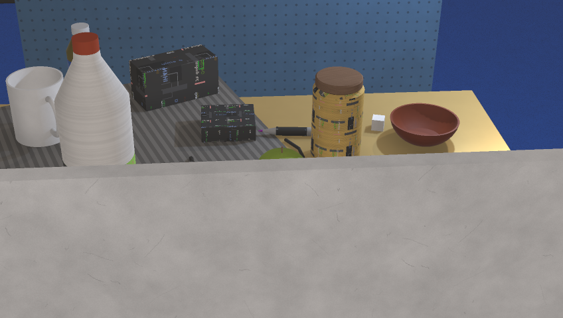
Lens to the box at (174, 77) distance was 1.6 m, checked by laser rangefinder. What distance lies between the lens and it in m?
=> 1.6 m
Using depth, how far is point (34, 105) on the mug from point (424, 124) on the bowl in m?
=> About 0.71 m
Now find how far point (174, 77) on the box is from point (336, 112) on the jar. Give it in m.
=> About 0.39 m
